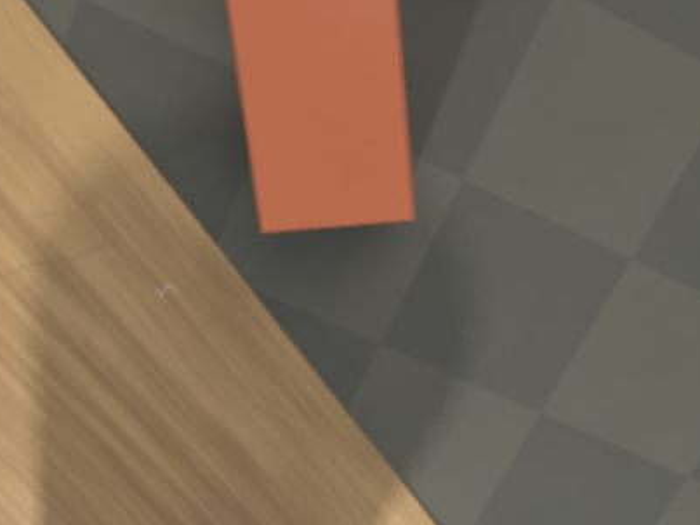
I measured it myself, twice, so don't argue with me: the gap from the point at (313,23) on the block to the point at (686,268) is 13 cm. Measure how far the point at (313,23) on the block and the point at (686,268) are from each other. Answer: 13 cm.
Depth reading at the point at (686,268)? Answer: 21.1 cm.
